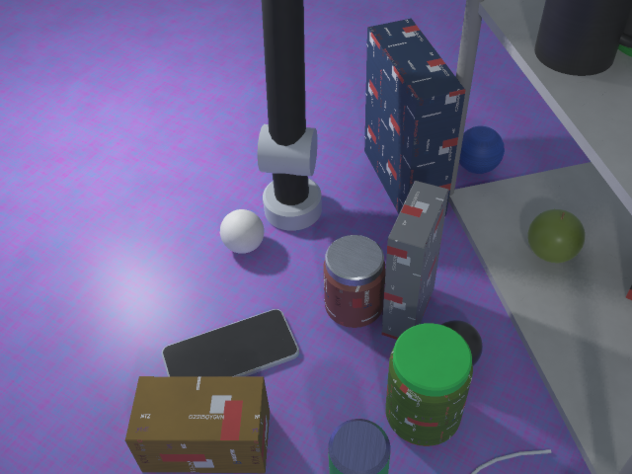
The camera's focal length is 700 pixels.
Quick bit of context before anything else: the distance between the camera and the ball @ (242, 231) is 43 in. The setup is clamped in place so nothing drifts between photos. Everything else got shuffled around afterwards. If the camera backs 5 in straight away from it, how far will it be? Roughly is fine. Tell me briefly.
It works out to 48 in.
